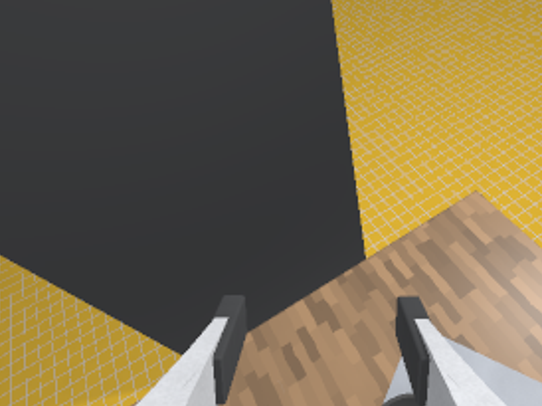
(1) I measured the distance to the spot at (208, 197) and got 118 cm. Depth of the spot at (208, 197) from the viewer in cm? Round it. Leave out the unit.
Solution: 118
